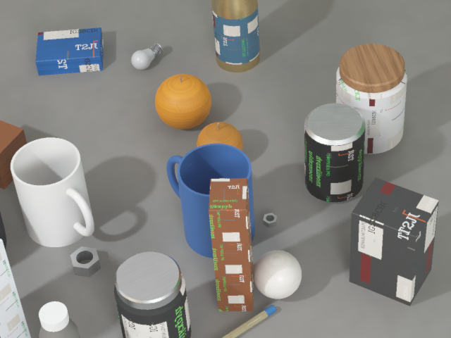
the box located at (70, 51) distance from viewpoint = 1.68 m.
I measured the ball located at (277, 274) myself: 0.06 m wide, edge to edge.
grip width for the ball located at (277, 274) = 0.06 m.
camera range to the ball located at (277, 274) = 1.46 m.
